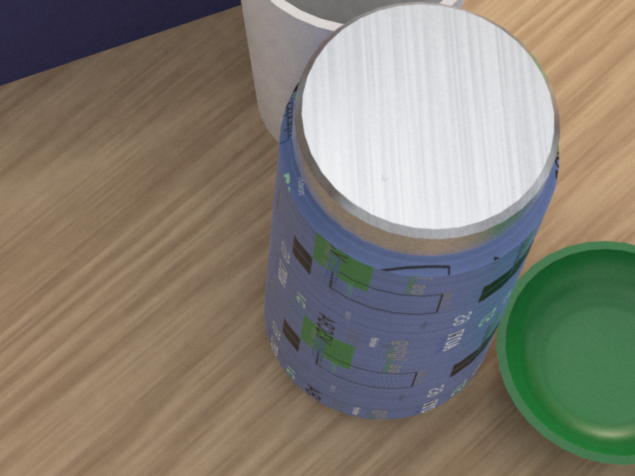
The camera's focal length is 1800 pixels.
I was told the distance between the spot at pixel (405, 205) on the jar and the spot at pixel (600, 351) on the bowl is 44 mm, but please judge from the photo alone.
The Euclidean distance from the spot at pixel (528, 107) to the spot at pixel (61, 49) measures 216 mm.
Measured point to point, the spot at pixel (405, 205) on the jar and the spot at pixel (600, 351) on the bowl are 166 mm apart.
